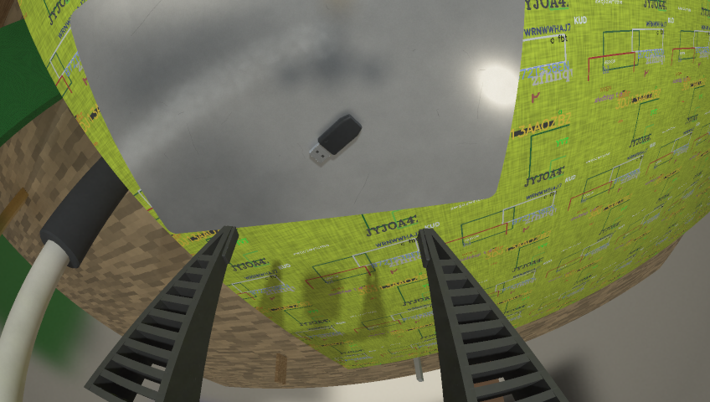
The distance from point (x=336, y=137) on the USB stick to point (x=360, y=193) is 5.9 centimetres.
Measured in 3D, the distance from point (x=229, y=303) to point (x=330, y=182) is 208.7 centimetres.
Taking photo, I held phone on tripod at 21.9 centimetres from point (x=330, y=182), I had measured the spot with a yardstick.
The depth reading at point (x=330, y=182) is 21.9 centimetres.
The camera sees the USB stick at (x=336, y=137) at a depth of 18.5 centimetres.
